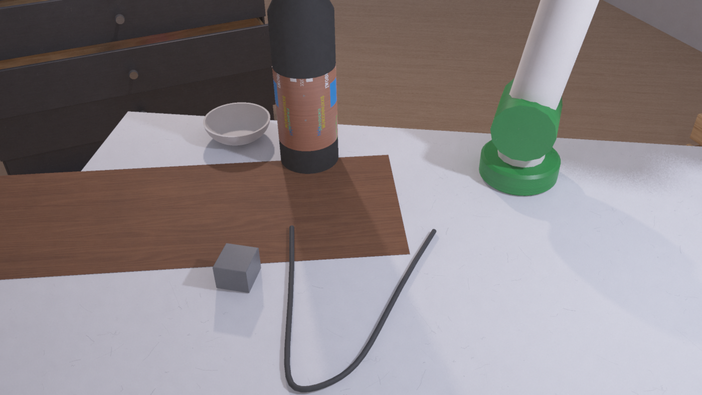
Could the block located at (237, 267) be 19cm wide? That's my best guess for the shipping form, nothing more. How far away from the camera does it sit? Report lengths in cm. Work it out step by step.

Physical size ≈ 5.5 cm
Edges: (214, 264), (259, 271)
Apparent size = √((259 − 214)² + (271 − 264)²) = 46 px
Focal length ≈ 670 px
Distance from the camera = focal length × physical size ÷ apparent size = 670 × 5.5 ÷ 46 = 80.1 cm
